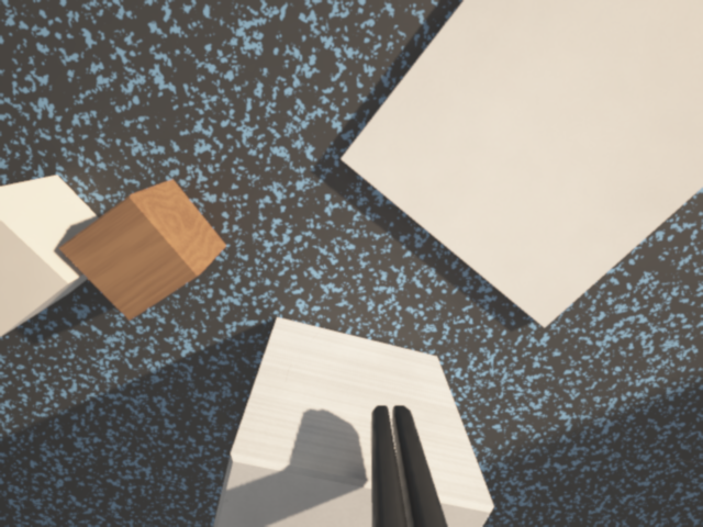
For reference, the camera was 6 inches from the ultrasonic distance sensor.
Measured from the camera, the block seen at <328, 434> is 3.4 inches away.
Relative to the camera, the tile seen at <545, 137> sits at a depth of 4 inches.
